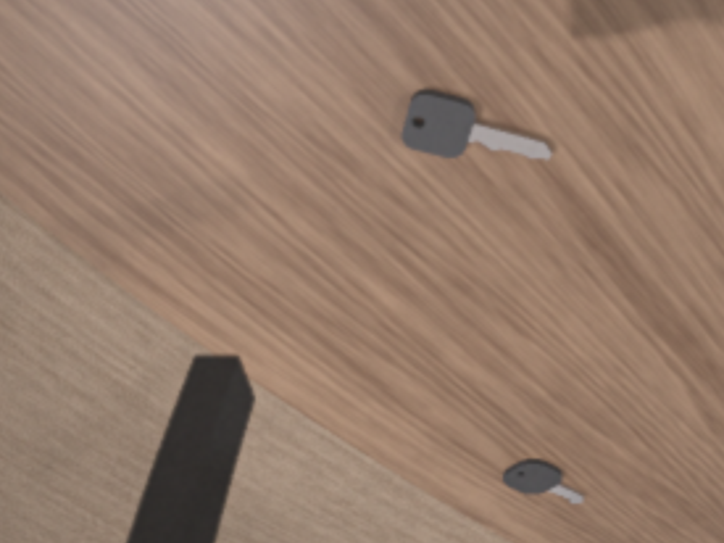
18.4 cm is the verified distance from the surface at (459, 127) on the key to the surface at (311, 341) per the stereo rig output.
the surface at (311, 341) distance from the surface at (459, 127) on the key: 18.4 cm.
